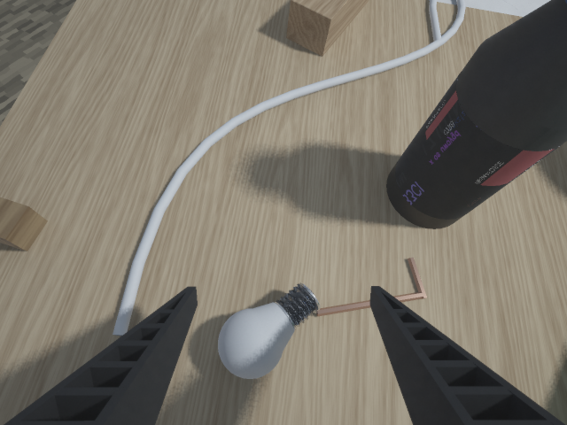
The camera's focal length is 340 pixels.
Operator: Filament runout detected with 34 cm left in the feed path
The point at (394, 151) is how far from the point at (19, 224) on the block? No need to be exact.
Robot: 22 cm
